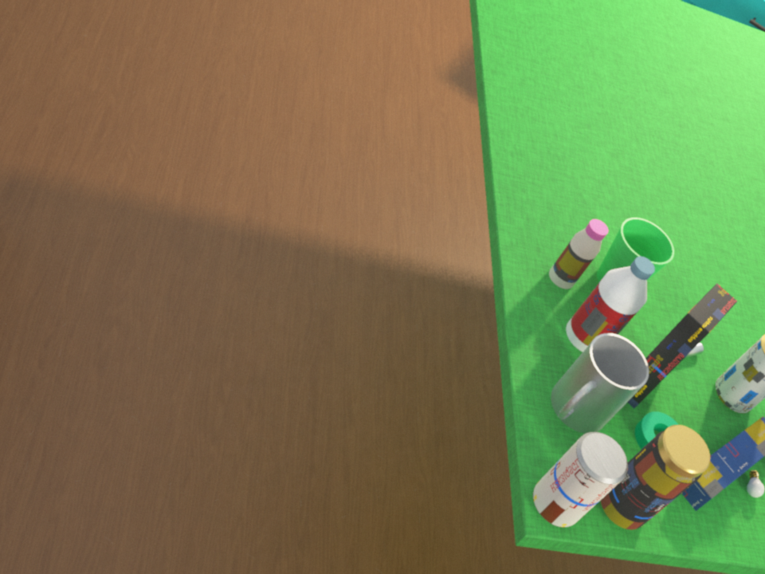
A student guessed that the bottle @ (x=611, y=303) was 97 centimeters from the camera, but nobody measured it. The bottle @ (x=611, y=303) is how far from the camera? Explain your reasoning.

Real size ≈ 6.4 cm
Edges: (594, 288), (630, 319)
Size in the image = √((630 − 594)² + (319 − 288)²) = 48 px
Focal length ≈ 910 px
Depth = focal length × real size ÷ size in the image = 910 × 6.4 ÷ 48 = 121.3 cm
